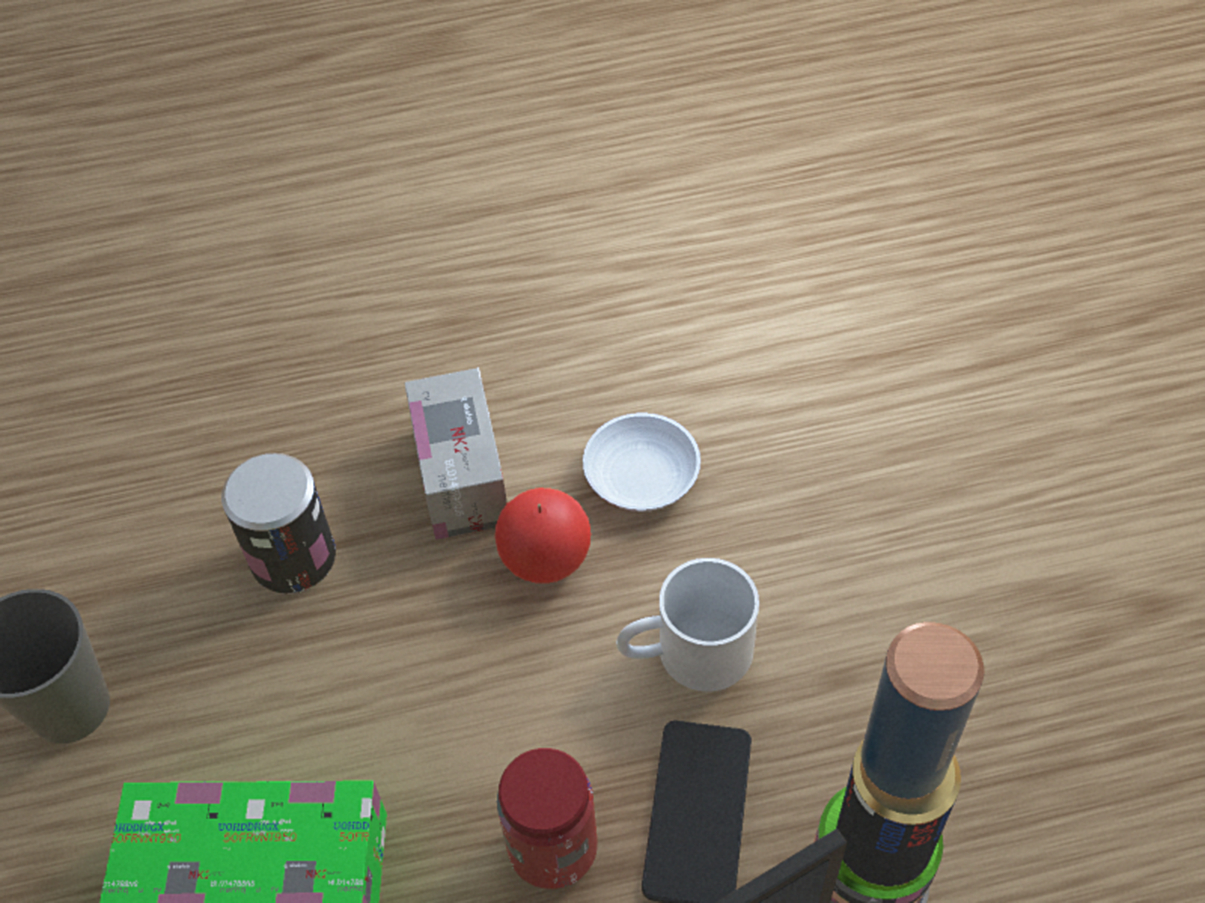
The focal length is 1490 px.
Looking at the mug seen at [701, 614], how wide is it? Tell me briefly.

Width-wise, the mug seen at [701, 614] comes in at 8.6 cm.

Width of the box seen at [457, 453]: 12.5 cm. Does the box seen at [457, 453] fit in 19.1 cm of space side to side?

yes

